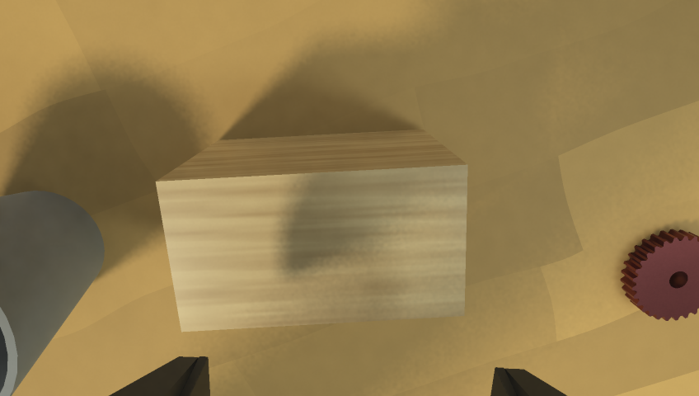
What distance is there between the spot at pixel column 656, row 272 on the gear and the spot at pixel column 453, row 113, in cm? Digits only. 12.5
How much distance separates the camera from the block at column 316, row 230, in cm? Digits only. 14.4
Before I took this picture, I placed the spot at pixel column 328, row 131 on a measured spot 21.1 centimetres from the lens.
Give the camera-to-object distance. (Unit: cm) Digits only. 21.1
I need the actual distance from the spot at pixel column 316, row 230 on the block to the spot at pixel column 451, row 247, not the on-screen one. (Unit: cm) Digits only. 4.2
